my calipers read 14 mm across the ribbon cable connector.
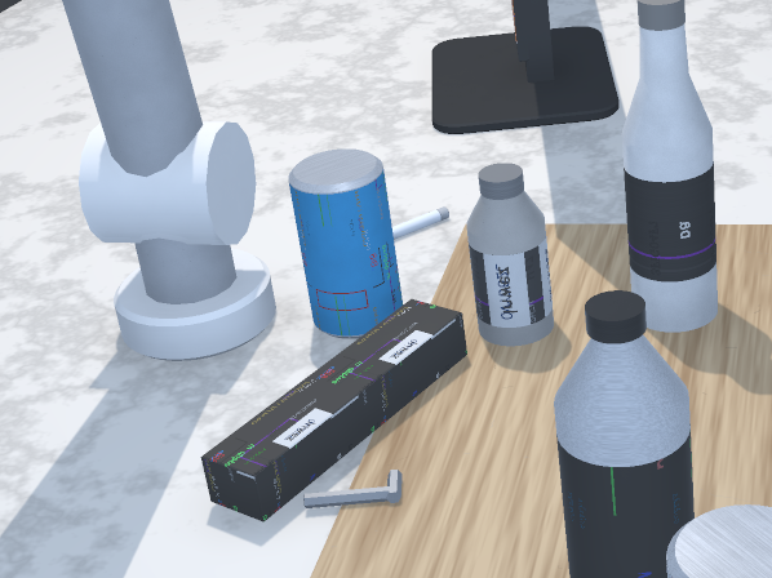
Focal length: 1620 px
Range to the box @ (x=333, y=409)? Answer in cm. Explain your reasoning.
True size ≈ 5.4 cm
Edge pixels: (311, 374), (361, 440)
Apparent size = √((361 - 311)² + (440 - 374)²) = 83 px
Distance from the camera = focal length · true size / apparent size = 1620 · 5.4 / 83 = 105.4 cm
